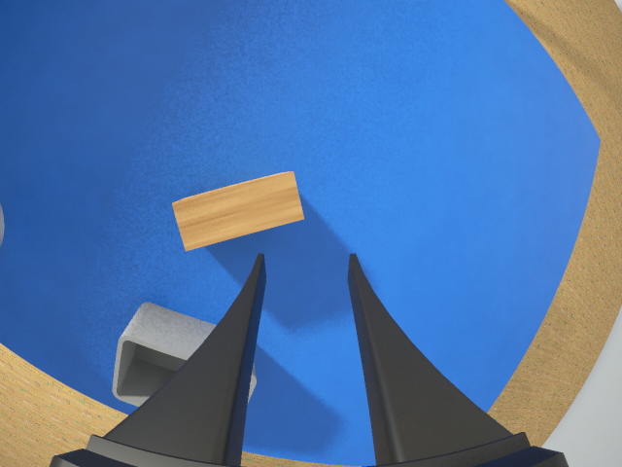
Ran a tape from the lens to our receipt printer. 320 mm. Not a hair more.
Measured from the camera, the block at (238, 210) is 221 mm away.
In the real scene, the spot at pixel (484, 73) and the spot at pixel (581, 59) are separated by 2537 mm, point to point.
